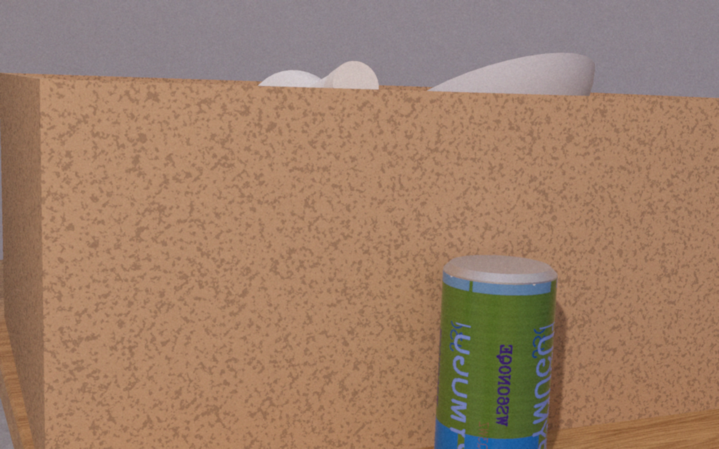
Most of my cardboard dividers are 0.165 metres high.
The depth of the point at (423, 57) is 3.25 metres.
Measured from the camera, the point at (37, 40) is 3.541 metres away.
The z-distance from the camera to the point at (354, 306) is 0.563 metres.
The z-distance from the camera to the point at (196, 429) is 0.536 metres.
